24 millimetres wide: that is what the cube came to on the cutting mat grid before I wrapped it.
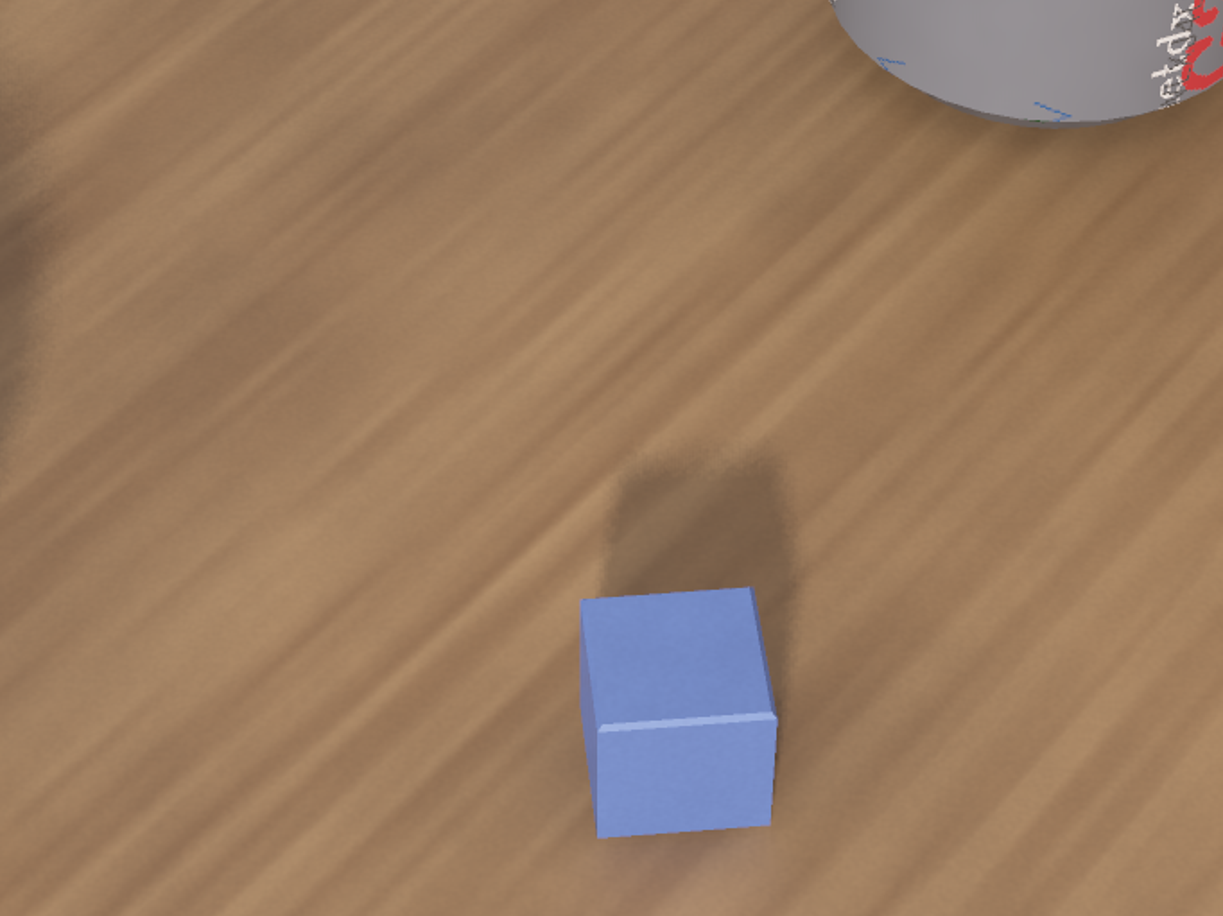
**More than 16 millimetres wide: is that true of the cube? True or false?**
true

